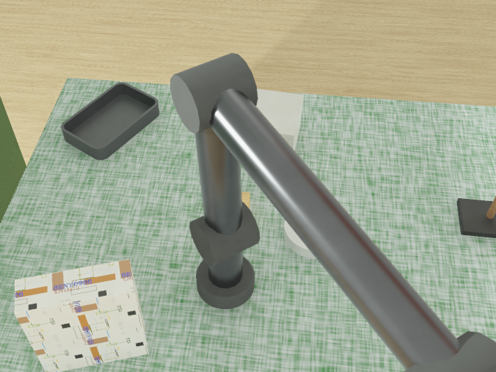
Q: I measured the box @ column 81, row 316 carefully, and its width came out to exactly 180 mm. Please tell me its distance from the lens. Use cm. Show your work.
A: Real span = 18.0 cm, as given
Opposite edges: (22, 328), (139, 305)
Span in the image = sqrt((139 - 22)^2 + (328 - 305)^2) = 119 px
Focal length ≈ 610 px
Depth = focal length * real span / span in the image = 610 * 18.0 / 119 = 92.3 cm
